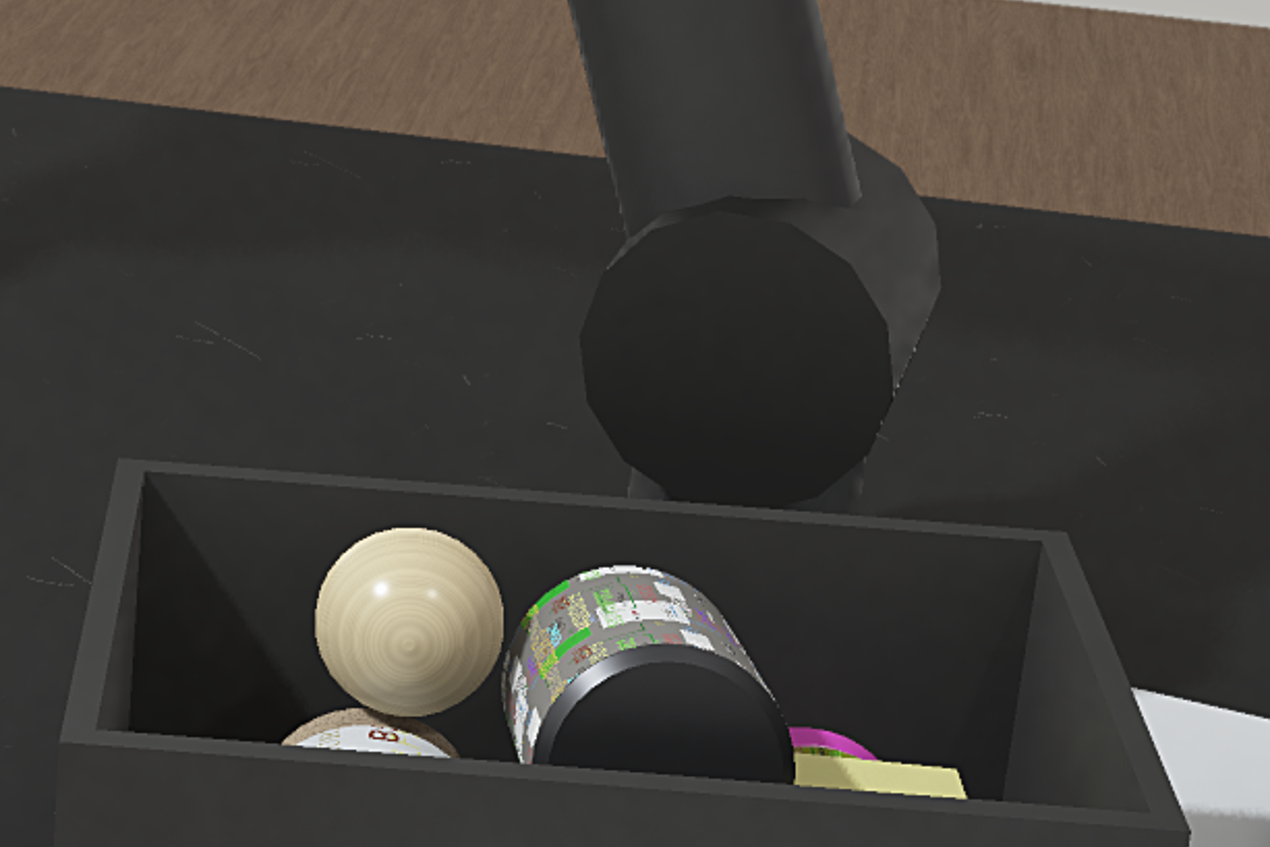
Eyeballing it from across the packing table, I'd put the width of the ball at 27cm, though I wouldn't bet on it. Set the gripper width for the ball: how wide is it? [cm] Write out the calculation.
Depth ≈ 108.1 cm
Edge pixels: (315, 622), (502, 622)
Size in pixels = 502 - 315 = 187 px
Focal length ≈ 3650 px
Actual size = depth * size in pixels / focal length = 108.1 * 187 / 3650 = 5.5 cm
